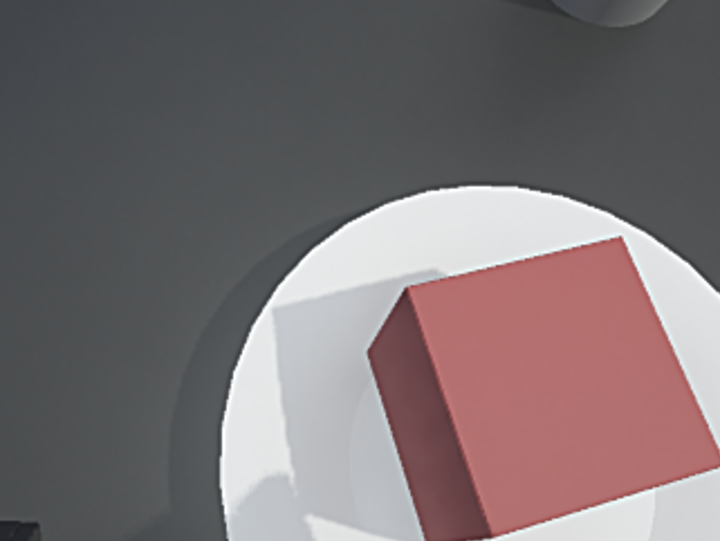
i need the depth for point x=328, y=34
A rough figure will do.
It's 24 cm away.
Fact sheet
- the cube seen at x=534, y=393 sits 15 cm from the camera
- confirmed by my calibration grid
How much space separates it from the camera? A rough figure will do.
15 cm.
